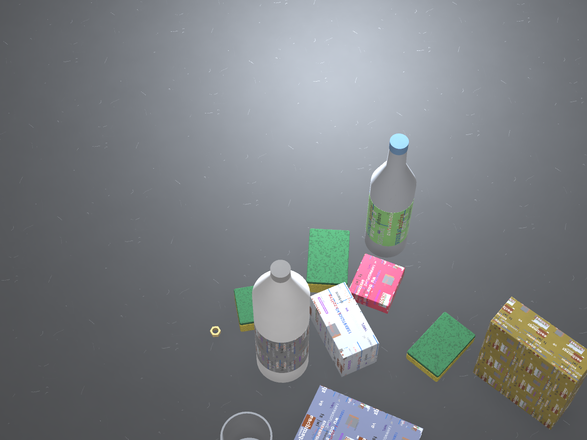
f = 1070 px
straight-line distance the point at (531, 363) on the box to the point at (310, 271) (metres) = 0.42
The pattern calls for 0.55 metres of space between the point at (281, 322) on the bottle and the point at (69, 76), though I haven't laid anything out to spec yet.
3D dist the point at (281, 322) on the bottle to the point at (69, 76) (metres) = 0.82
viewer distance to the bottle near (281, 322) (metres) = 1.6
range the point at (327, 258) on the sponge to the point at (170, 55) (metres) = 0.59
